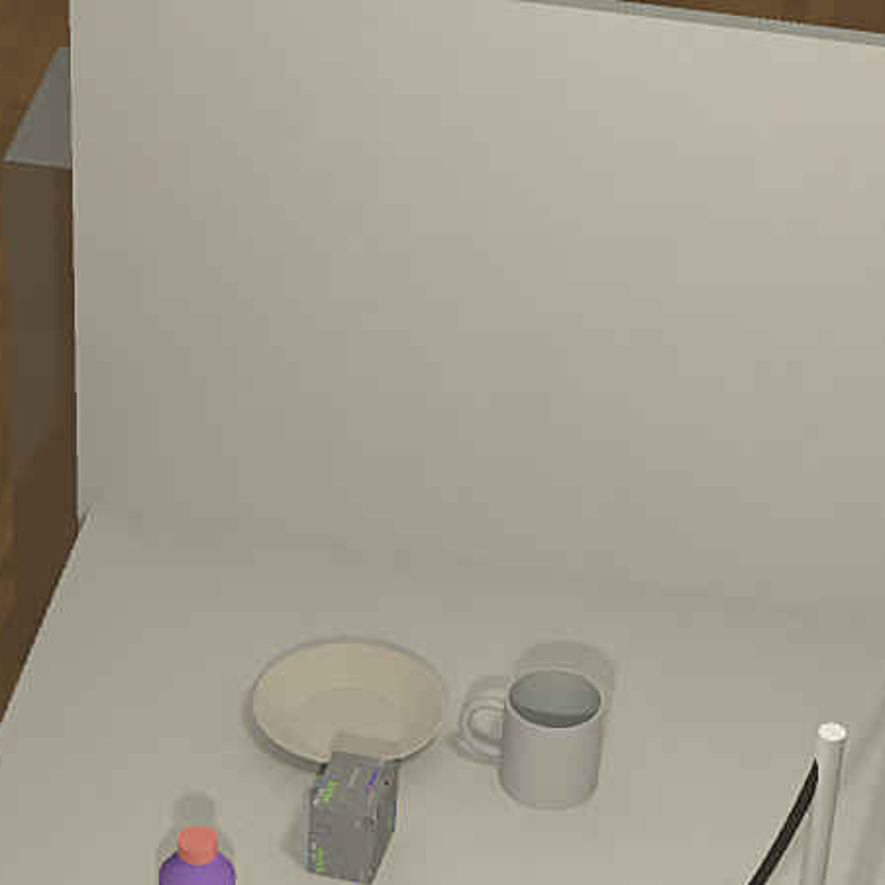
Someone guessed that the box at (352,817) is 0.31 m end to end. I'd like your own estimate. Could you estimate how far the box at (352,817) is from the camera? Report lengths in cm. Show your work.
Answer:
Real size ~ 9.8 cm
Opposite edges: (340, 877), (364, 756)
Apparent size = sqrt((364 - 340)**2 + (877 - 756)**2) = 123 px
Focal length ~ 4080 px
Depth = focal length * real size / apparent size = 4080 * 9.8 / 123 = 325.1 cm
